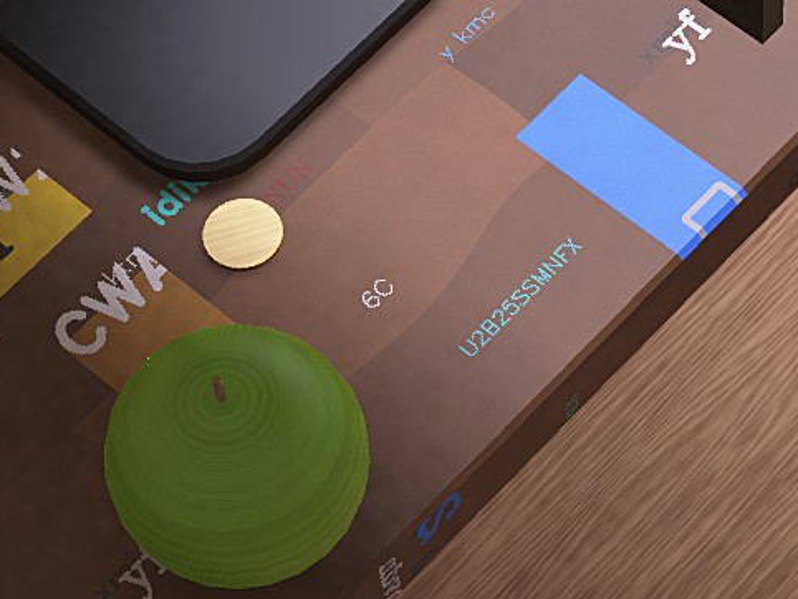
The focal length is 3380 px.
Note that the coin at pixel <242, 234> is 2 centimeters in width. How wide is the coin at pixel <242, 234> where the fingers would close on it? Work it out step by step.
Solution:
Physical size ≈ 2.0 cm (as stated)
No estimate is needed, so the answer is 2.0 cm.
